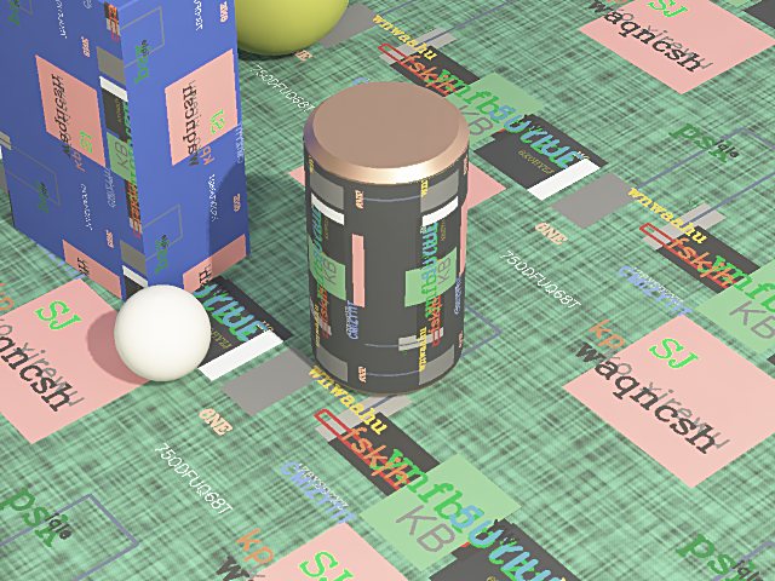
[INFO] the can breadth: 6 centimetres.
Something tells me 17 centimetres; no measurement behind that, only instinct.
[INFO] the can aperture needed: 6 centimetres.
